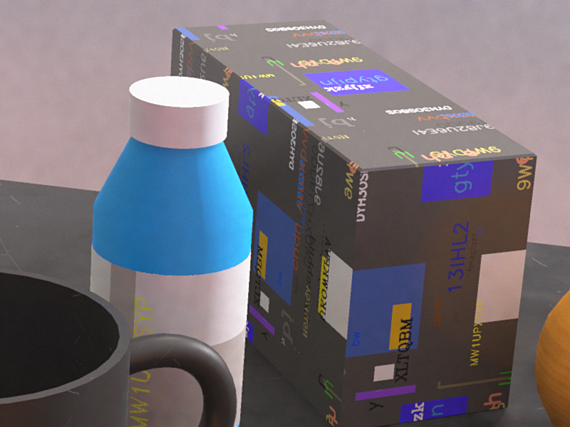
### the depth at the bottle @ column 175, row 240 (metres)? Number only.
0.604

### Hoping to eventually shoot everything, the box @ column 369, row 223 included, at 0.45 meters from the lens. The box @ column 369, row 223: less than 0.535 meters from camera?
no

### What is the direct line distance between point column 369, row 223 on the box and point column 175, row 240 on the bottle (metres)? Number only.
0.078

